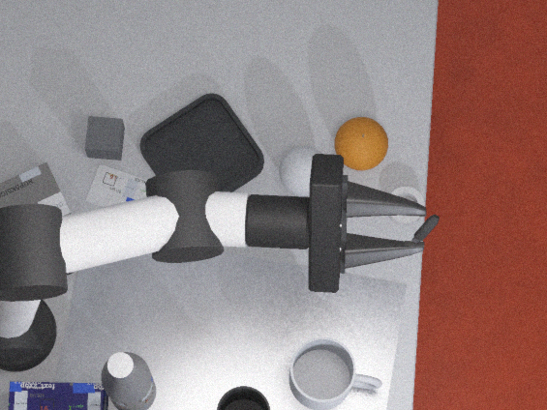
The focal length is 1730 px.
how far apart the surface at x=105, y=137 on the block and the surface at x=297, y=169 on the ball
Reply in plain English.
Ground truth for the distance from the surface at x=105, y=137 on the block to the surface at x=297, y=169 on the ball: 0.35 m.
Straight line: 0.35 m.
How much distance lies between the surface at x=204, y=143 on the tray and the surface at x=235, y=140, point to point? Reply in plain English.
It comes to 0.06 m.
